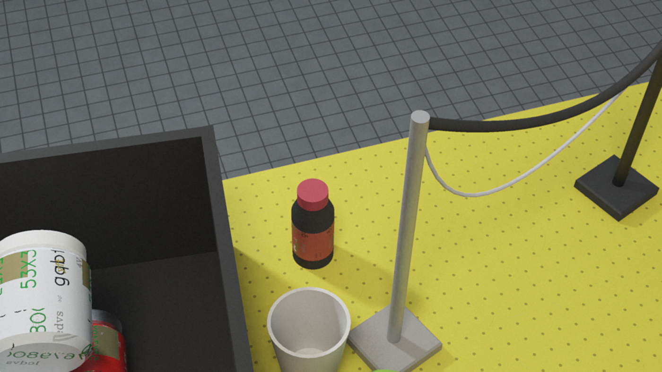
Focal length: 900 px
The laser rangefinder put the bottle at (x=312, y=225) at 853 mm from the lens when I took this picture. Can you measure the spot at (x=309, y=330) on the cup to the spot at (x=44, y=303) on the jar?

255 mm

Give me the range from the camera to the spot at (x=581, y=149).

1021 mm

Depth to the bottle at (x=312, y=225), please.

853 mm

